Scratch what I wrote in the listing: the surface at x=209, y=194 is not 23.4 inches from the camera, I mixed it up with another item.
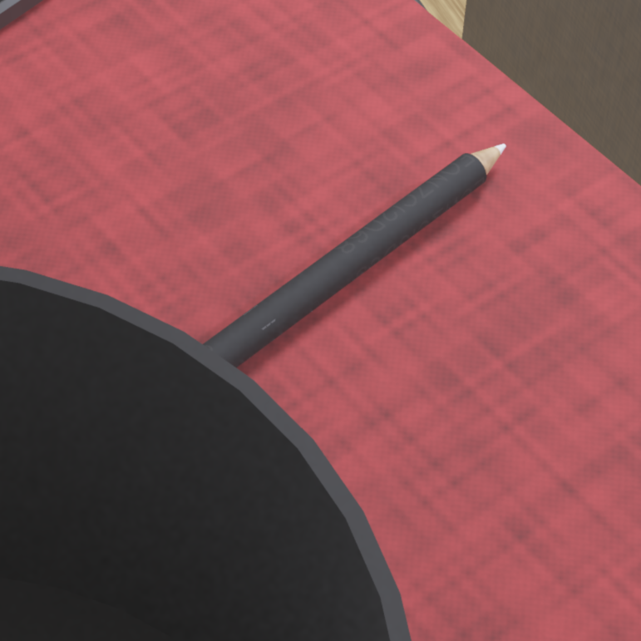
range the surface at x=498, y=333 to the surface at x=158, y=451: 4.9 inches.
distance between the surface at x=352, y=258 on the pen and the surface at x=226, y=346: 1.5 inches.
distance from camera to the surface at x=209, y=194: 17.5 inches.
